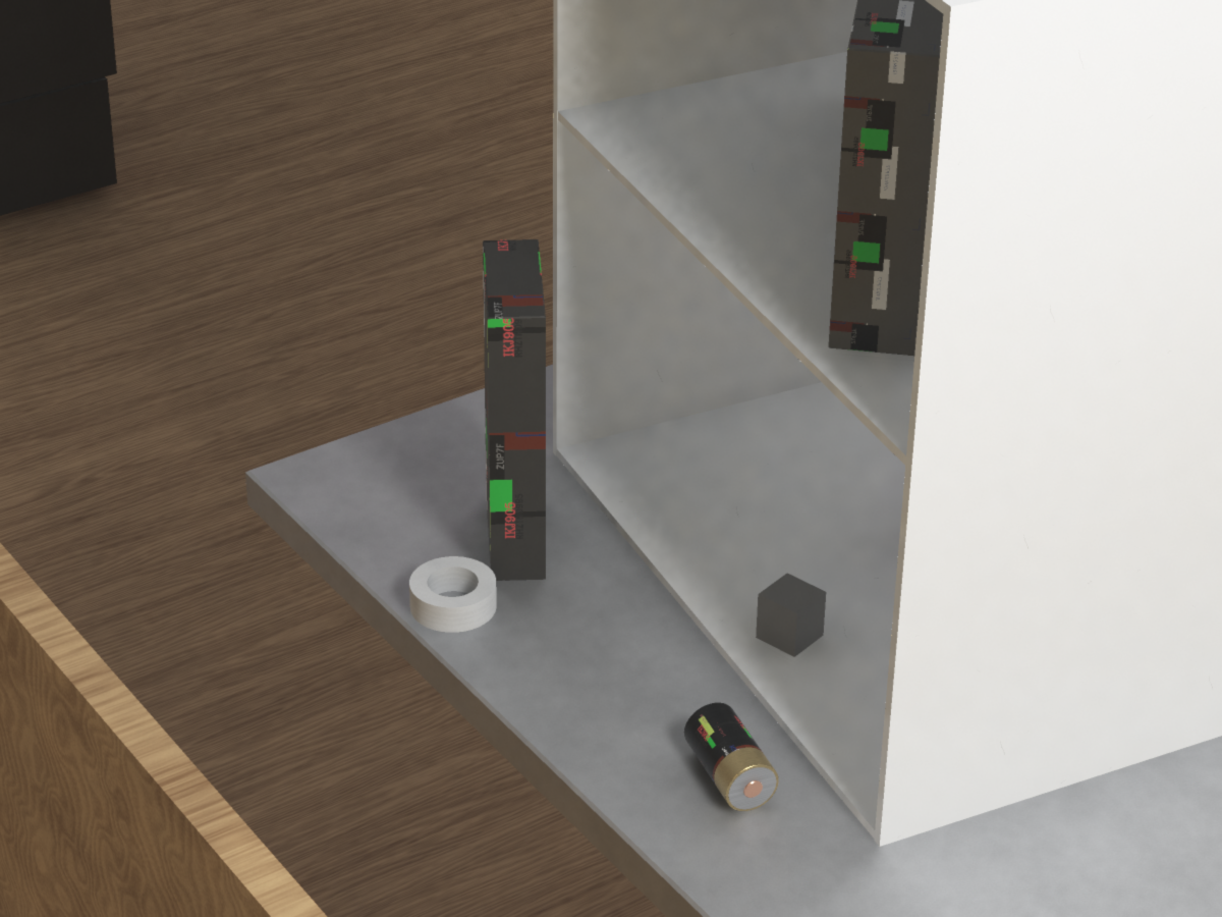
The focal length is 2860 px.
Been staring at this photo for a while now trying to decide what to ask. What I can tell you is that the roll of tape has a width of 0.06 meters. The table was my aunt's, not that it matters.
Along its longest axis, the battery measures 0.08 meters.
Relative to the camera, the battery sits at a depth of 1.84 meters.
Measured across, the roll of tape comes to 0.06 meters.
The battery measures 0.04 meters across.
